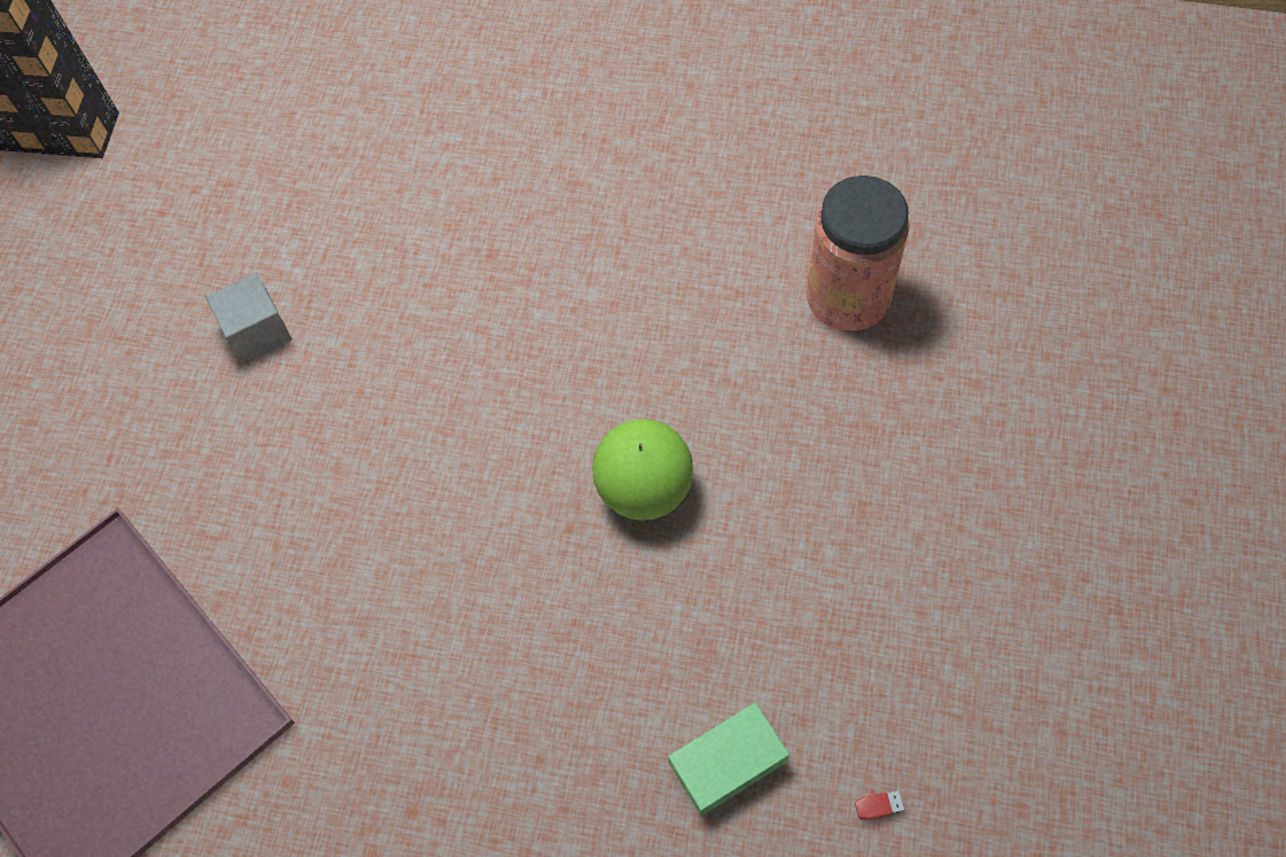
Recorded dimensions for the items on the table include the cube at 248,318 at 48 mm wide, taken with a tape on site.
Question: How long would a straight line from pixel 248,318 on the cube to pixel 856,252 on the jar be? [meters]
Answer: about 0.513 m

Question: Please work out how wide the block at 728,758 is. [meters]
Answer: about 0.048 m

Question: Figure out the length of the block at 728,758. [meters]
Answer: about 0.078 m

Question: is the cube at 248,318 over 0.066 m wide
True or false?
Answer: false

